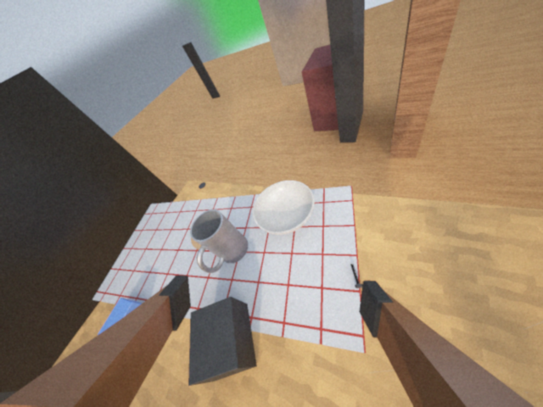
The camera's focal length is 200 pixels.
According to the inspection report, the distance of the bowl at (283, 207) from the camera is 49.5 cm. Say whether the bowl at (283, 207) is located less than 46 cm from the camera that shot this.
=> no
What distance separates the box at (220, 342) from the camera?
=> Depth: 30.2 cm.
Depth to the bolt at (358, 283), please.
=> That's 33.7 cm.
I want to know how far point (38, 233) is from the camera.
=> It's 57.5 cm away.
